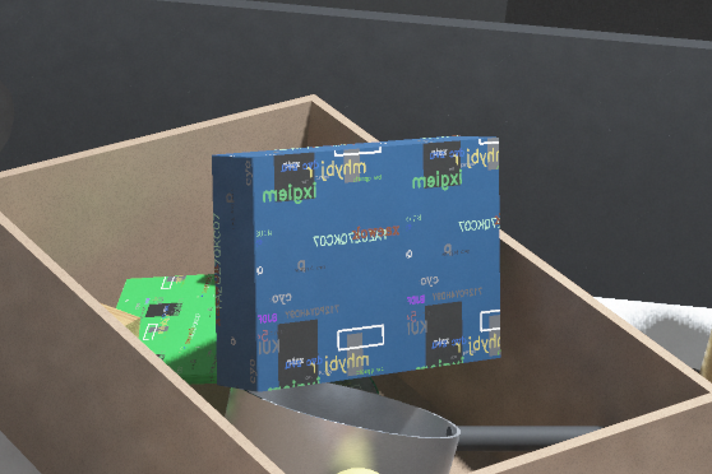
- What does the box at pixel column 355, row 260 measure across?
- 0.2m.
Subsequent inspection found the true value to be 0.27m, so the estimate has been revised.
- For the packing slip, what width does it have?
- 0.27m.
